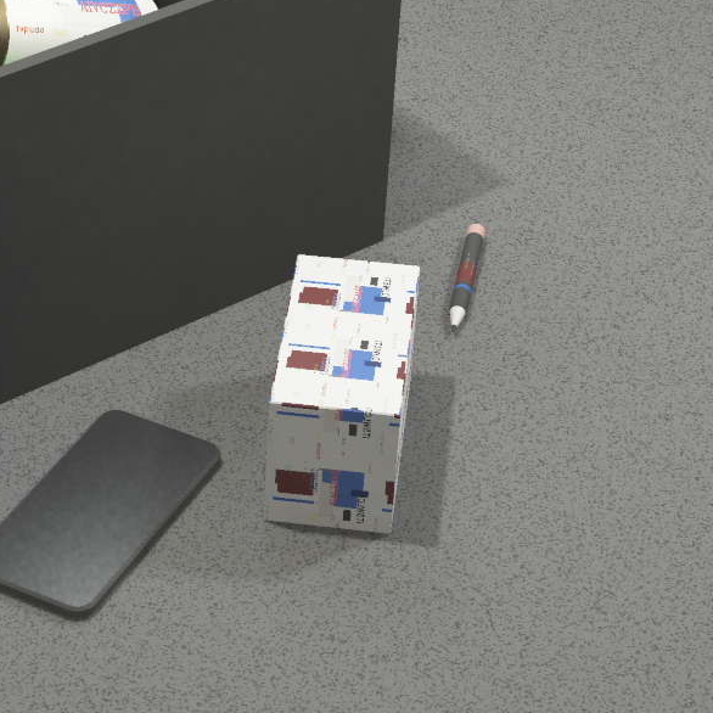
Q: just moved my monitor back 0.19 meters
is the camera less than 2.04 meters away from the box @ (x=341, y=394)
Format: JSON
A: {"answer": true}
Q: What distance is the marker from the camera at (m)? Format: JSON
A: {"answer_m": 1.71}
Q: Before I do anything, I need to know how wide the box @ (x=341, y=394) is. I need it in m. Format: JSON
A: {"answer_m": 0.07}
